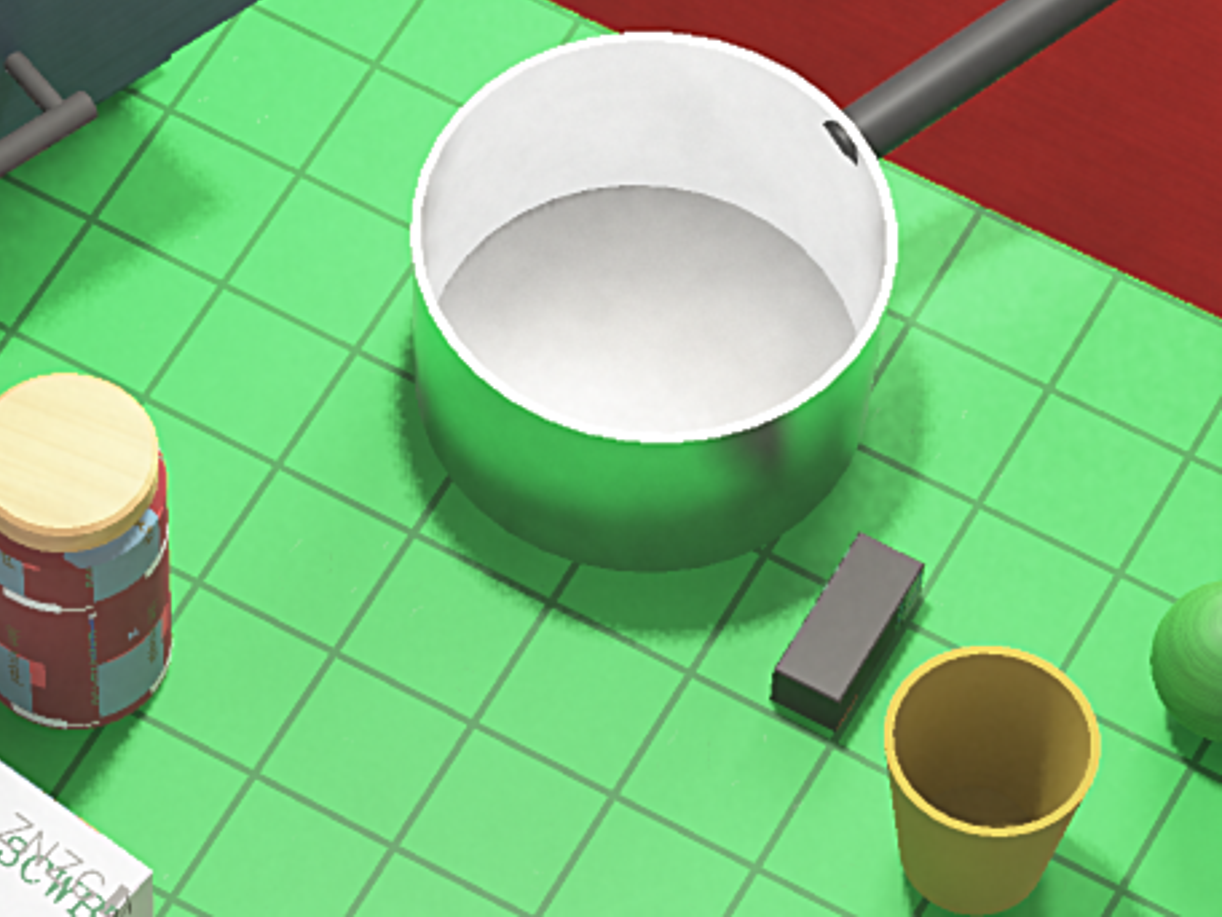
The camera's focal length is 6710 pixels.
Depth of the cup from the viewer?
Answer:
2.33 m
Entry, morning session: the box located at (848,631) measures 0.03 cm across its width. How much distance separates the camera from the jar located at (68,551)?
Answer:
2.25 m
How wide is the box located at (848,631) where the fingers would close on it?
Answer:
That 0.03 cm doesn't fit this picture. I'd estimate 0.03 m.
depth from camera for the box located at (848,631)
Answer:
2.35 m
